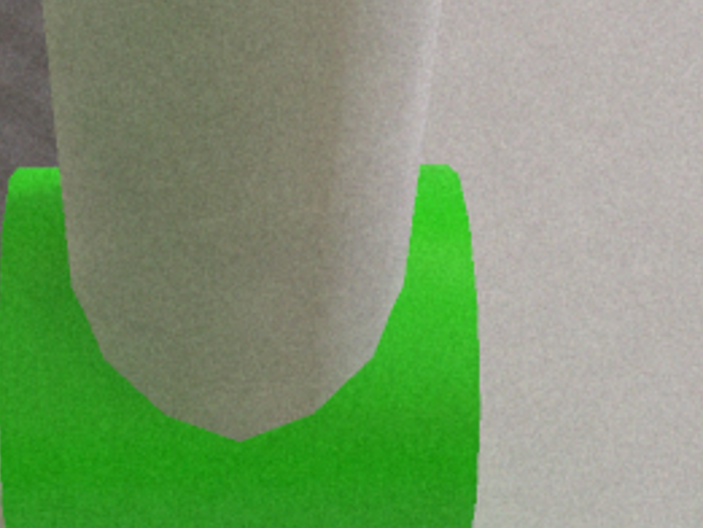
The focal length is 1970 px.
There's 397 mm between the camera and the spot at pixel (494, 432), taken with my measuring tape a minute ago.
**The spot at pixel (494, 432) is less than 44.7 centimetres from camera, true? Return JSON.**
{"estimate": true}

